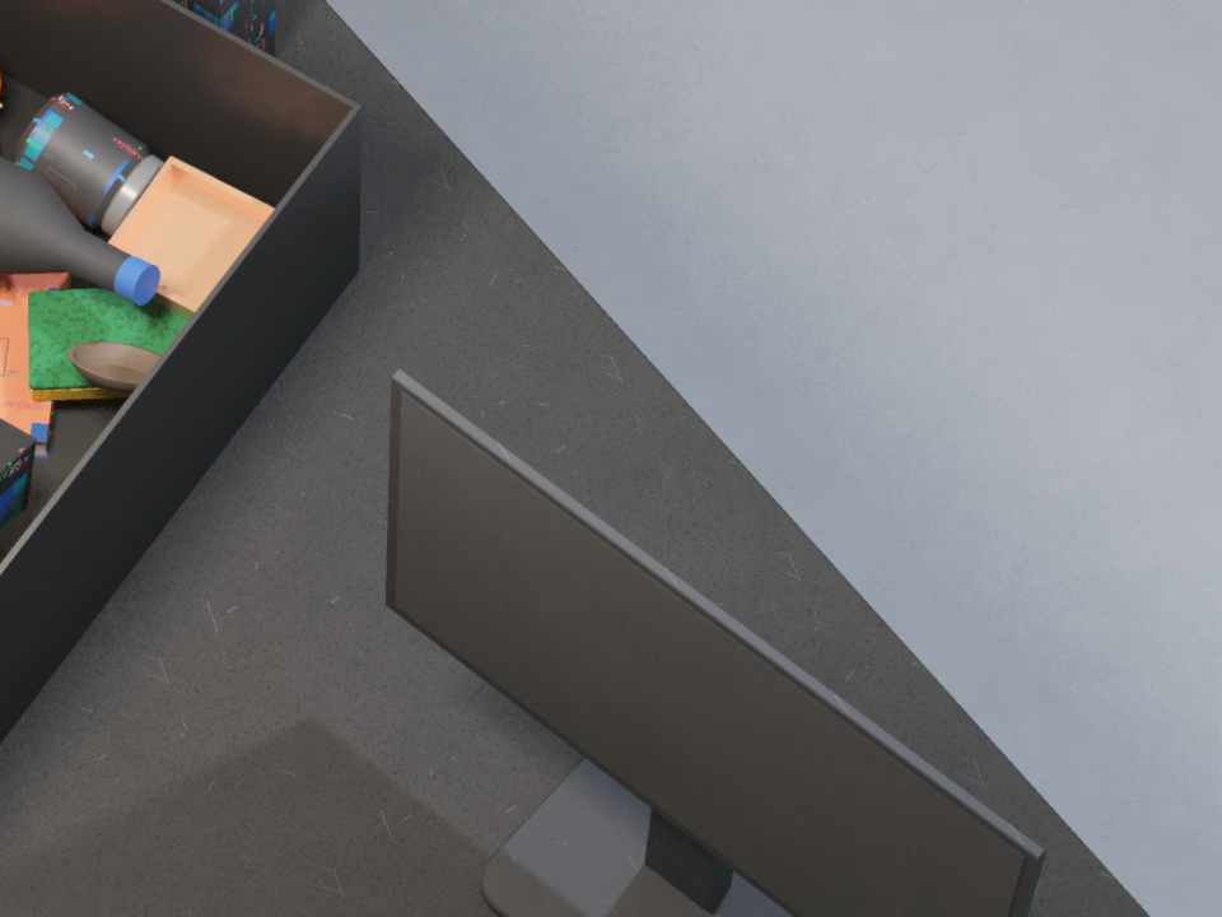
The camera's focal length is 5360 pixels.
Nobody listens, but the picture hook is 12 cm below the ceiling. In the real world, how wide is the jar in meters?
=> Roughly 0.06 meters.
